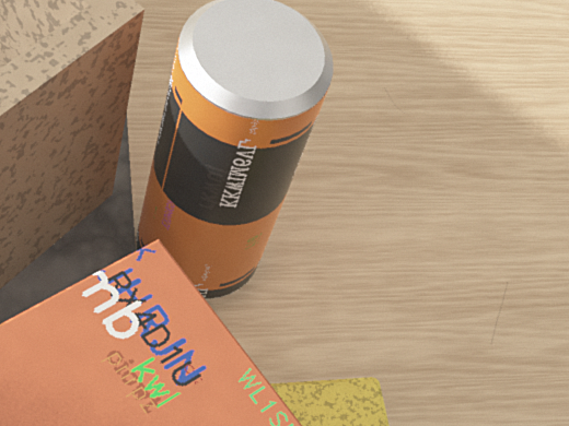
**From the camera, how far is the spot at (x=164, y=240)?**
0.461 m

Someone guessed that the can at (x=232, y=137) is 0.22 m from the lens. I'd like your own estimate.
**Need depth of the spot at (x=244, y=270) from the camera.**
0.479 m

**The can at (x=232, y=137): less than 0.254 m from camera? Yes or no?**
no

